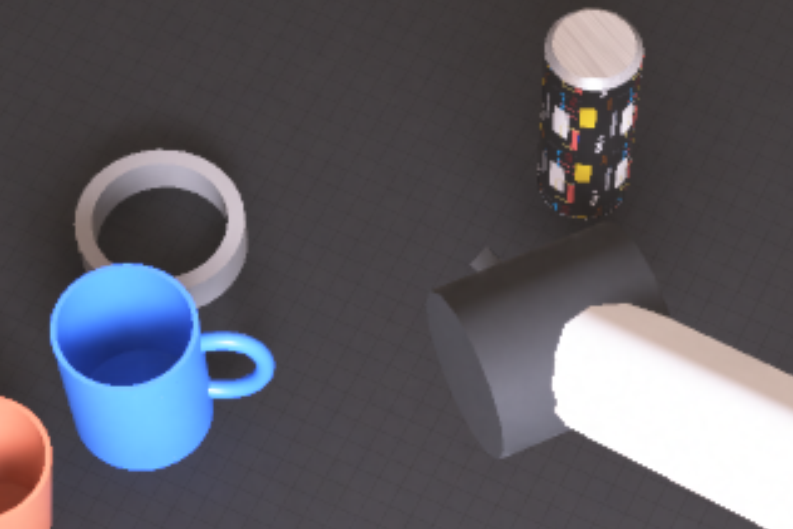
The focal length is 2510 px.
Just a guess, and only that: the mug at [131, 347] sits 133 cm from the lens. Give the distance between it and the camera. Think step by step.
Physical span: about 10.4 cm
Opposite edges: (75, 284), (206, 430)
Span in the image = sqrt((206 - 75)^2 + (430 - 284)^2) = 196 px
Distance from the camera = focal length * physical span / span in the image = 2510 * 10.4 / 196 = 133.2 cm
